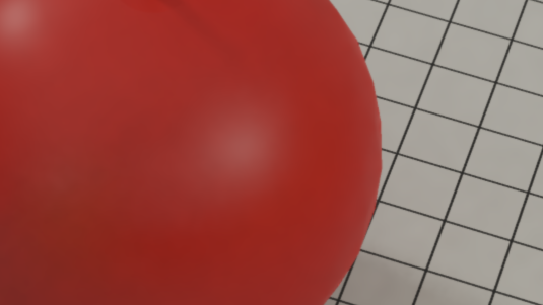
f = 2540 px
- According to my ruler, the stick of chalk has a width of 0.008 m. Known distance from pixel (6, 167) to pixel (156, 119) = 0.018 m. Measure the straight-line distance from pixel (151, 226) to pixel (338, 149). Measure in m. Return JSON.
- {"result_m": 0.025}
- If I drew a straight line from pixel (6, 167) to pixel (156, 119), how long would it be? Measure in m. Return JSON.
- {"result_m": 0.018}
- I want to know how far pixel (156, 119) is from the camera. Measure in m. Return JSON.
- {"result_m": 0.283}
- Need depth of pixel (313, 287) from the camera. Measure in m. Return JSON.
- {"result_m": 0.299}
